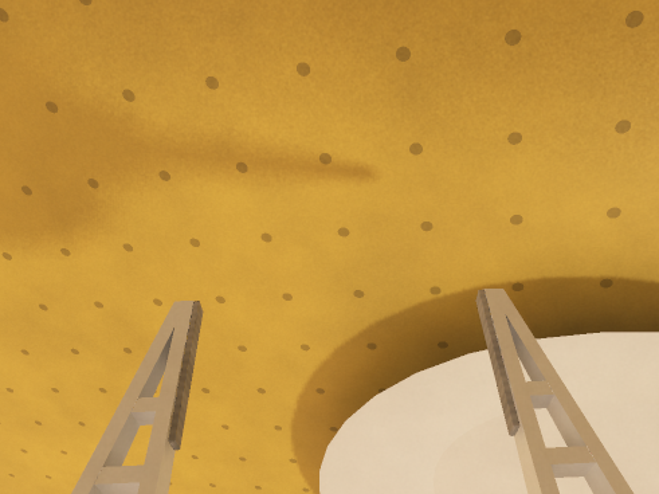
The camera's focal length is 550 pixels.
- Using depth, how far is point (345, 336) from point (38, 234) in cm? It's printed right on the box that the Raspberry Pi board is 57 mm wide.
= 11.1
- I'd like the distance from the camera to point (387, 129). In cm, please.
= 14.4
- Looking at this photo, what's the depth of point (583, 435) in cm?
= 9.6
